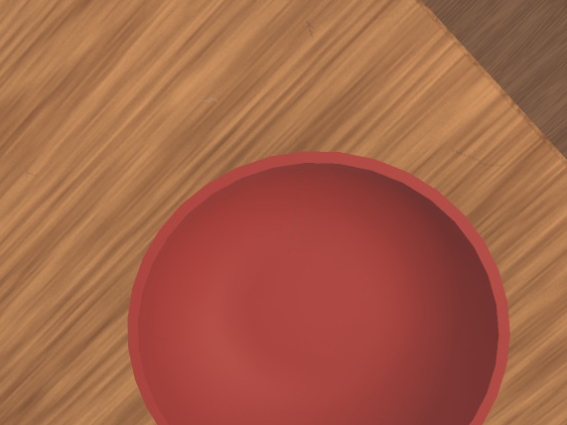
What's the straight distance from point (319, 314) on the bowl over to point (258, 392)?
3.3 cm
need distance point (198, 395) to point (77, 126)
9.3 cm
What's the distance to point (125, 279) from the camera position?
18.5 cm
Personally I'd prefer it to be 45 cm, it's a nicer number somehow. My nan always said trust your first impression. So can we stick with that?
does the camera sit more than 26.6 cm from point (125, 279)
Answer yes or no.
no
